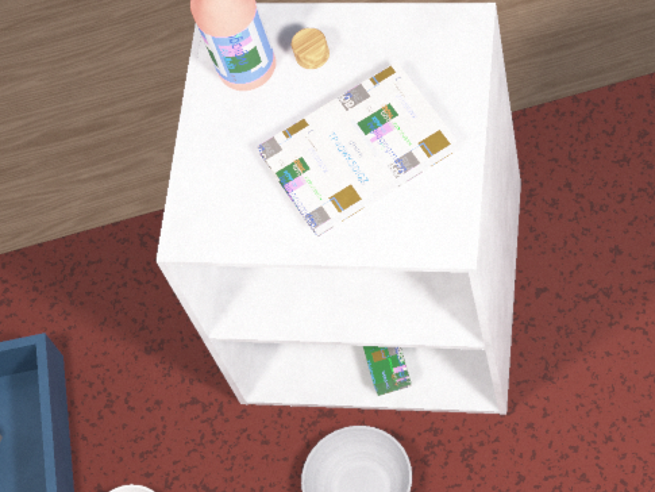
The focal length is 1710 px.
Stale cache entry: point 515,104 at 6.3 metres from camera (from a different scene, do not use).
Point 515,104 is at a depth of 3.28 metres.
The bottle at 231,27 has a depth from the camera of 1.71 metres.
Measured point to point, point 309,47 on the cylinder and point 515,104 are 1.53 metres apart.
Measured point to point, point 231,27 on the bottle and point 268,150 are 0.13 metres apart.
